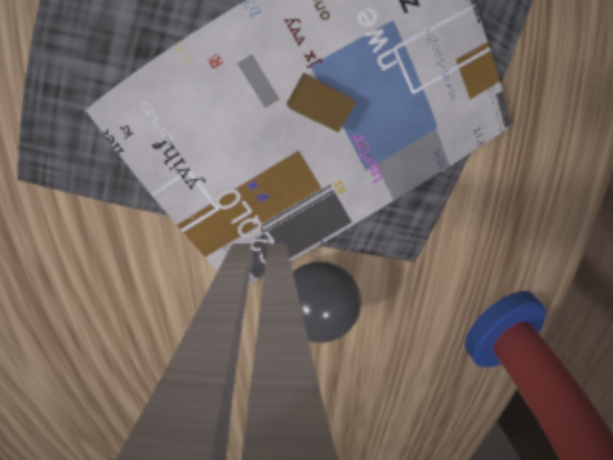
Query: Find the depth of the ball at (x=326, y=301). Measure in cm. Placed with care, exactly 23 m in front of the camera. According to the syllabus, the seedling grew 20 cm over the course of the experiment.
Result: Roughly 22.8 cm. The 23 m figure must have the wrong number or unit.
